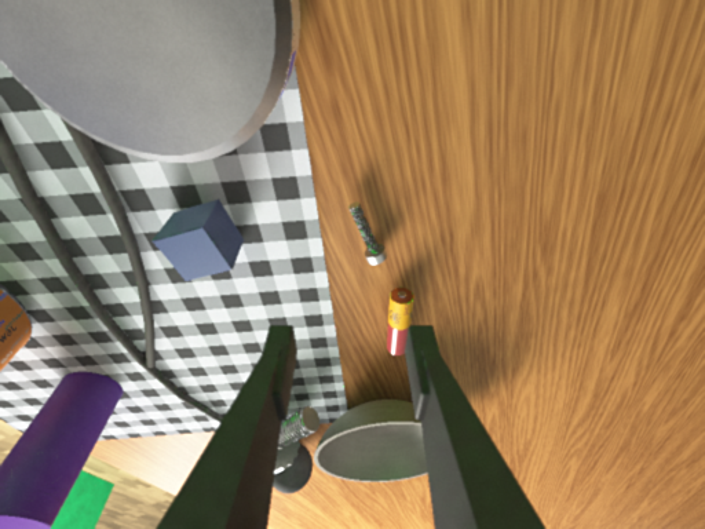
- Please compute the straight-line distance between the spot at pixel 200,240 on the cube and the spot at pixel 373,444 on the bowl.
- around 27.1 centimeters
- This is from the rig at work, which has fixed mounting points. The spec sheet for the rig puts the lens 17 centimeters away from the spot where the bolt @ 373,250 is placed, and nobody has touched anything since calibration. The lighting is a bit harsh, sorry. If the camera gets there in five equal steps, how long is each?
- 3.4 centimeters
